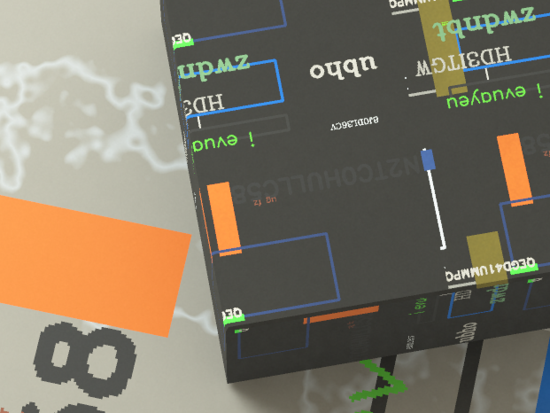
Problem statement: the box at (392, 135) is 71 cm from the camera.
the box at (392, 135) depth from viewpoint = 71 cm
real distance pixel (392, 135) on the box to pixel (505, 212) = 3 cm
